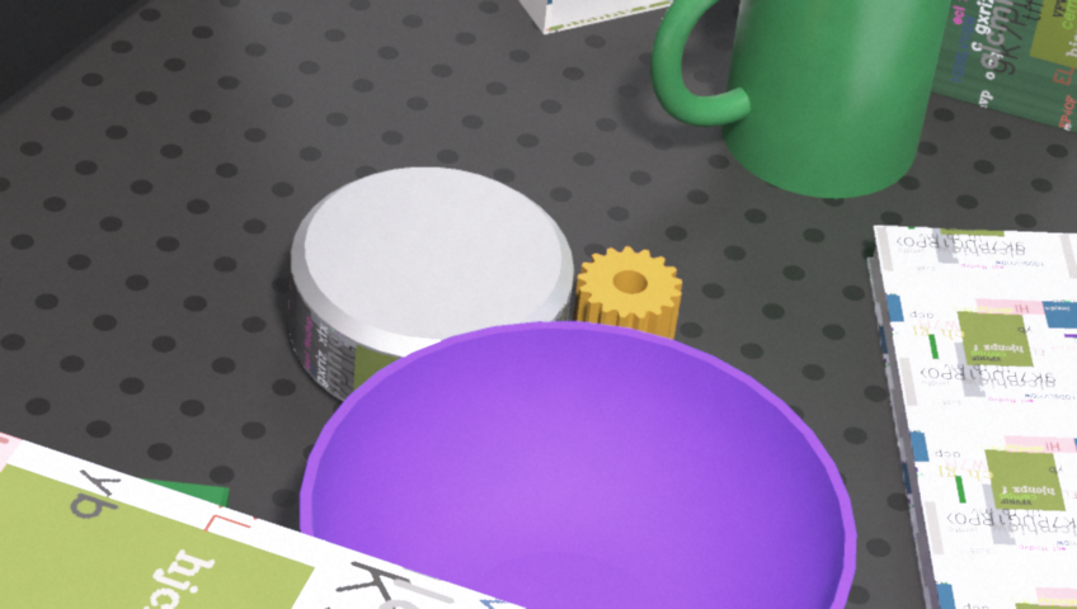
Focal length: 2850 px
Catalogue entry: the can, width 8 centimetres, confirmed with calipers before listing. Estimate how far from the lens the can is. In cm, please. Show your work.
Physical size: about 8.0 cm (given)
Opposite edges: (289, 312), (551, 219)
Size in the image = sqrt((551 - 289)^2 + (312 - 219)^2) = 278 px
Depth = focal length * physical size / size in the image = 2850 * 8.0 / 278 = 82.0 cm
